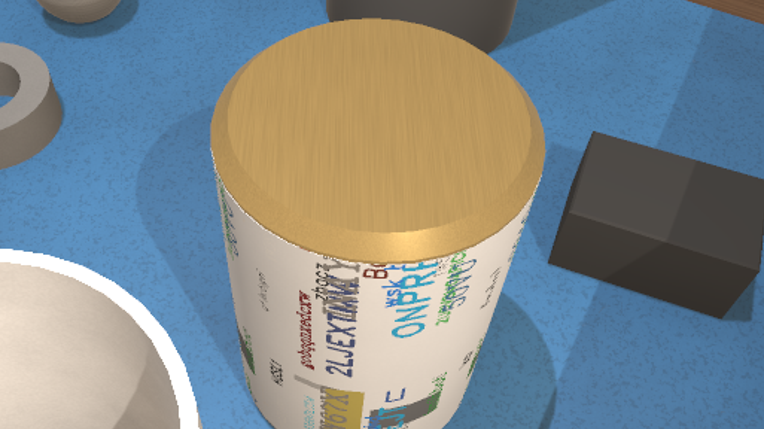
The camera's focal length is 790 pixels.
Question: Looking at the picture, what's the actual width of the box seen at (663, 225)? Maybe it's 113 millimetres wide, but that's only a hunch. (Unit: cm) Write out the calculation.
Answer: Distance ≈ 25.8 cm
Edge pixels: (567, 196), (760, 254)
Size in pixels = √((760 − 567)² + (254 − 196)²) = 202 px
Real size = distance × size in pixels / focal length = 25.8 × 202 / 790 = 6.6 cm
